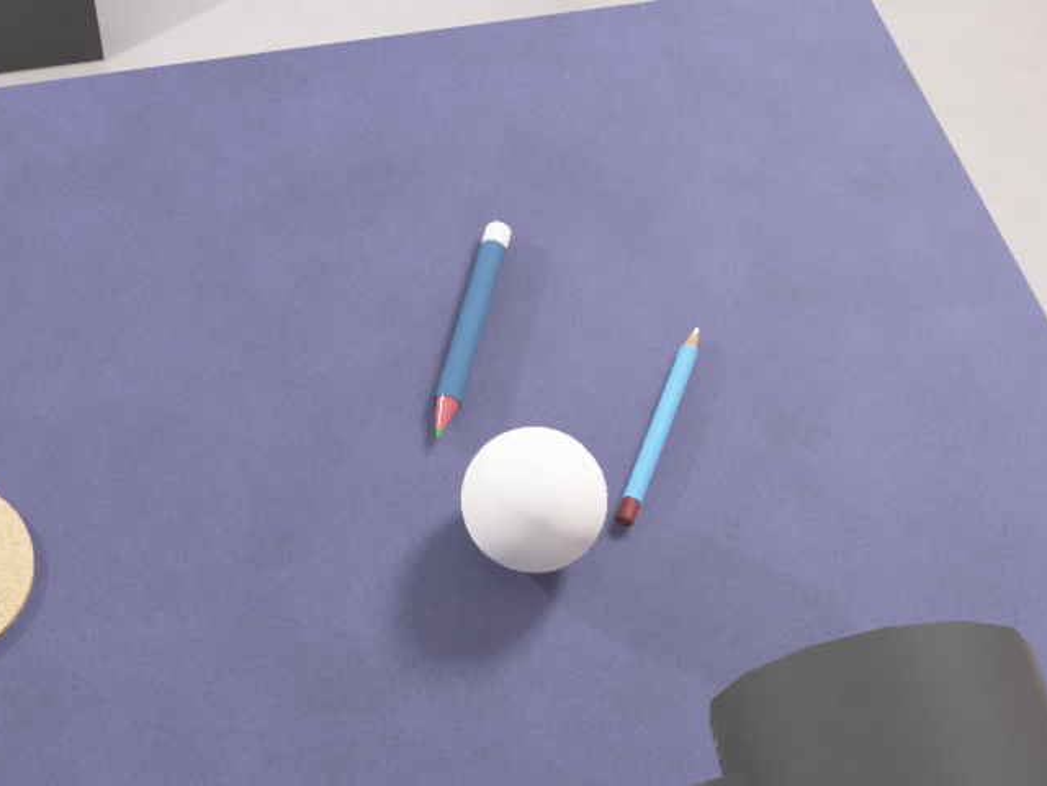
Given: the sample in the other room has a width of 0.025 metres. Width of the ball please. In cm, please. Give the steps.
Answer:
Depth: about 65.4 cm
Opposite edges: (462, 500), (606, 500)
Apparent size = 606 - 462 = 144 px
Focal length: about 1460 px
Actual size = depth * apparent size / focal length = 65.4 * 144 / 1460 = 6.5 cm
